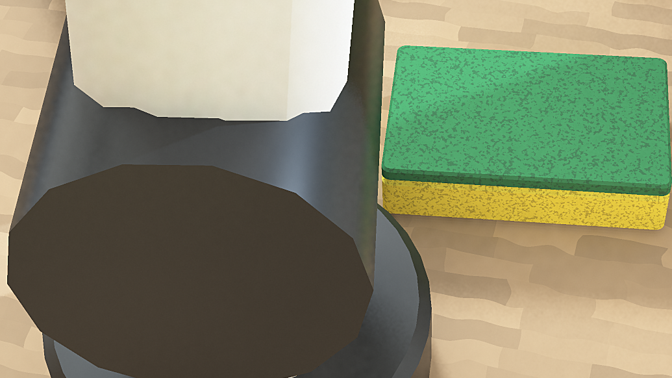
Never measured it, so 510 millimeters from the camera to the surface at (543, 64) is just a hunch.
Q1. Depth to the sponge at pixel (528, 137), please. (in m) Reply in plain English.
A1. Roughly 0.527 m.

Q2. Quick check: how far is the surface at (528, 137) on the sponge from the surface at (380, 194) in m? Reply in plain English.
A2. I get 0.06 m.

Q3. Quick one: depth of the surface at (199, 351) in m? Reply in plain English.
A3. 0.405 m.

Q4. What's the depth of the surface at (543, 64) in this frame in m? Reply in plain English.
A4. It's about 0.552 m away.

